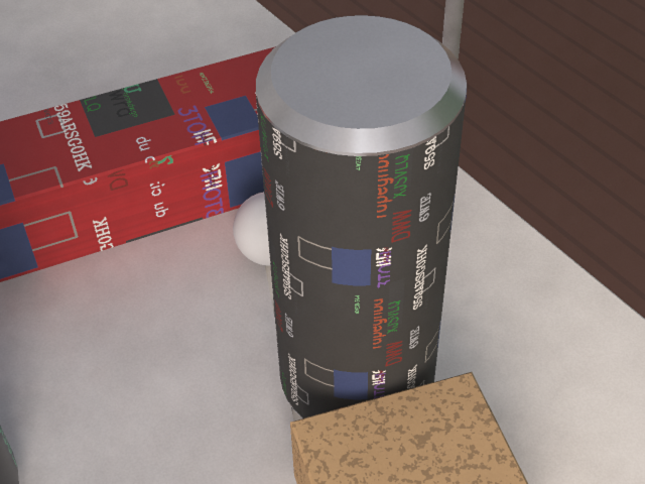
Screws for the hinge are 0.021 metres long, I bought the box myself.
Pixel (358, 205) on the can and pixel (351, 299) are 0.037 metres apart.
